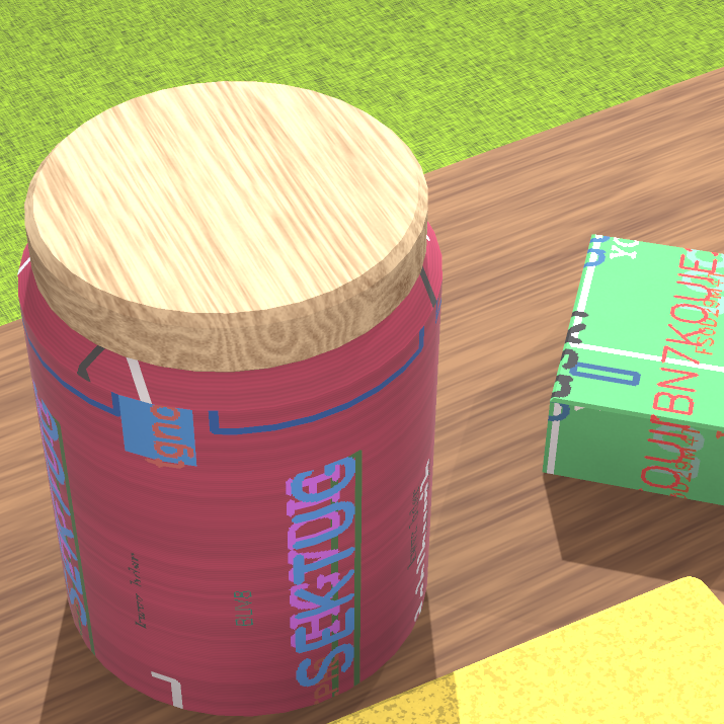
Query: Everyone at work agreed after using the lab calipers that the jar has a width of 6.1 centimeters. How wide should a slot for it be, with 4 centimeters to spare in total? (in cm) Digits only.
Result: 10.1
